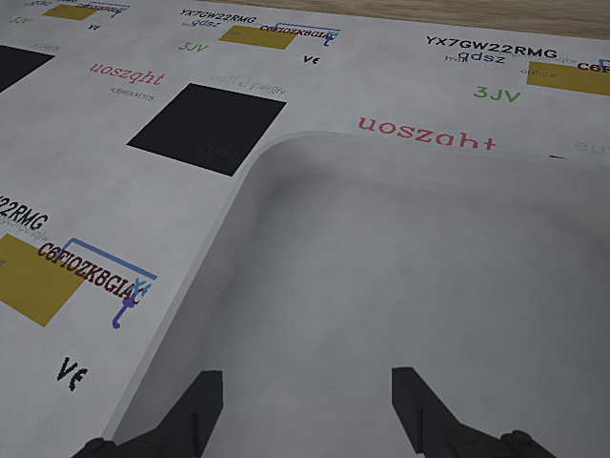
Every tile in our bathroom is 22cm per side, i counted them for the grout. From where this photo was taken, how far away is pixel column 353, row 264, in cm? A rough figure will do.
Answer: Pixel column 353, row 264 sits about 19cm away.
